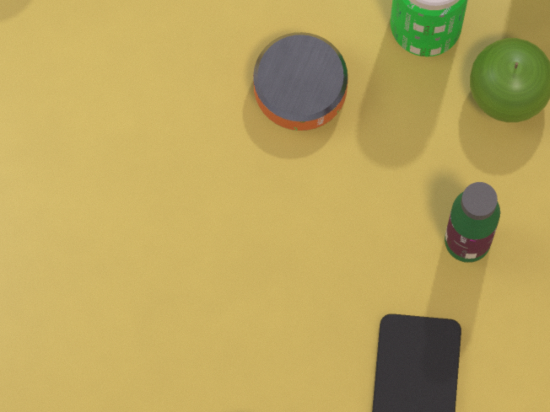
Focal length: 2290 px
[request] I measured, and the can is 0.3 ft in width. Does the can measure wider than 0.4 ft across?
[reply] nope
